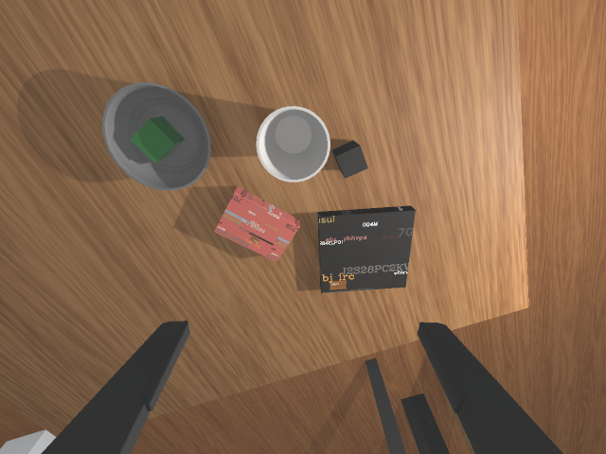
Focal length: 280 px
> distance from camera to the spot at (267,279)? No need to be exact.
approximately 50 centimetres
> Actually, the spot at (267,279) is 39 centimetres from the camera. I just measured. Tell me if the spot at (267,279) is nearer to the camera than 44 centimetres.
yes
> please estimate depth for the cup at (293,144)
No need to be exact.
approximately 31 centimetres
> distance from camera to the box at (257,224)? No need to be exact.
approximately 33 centimetres
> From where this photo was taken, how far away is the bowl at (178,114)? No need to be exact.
approximately 29 centimetres
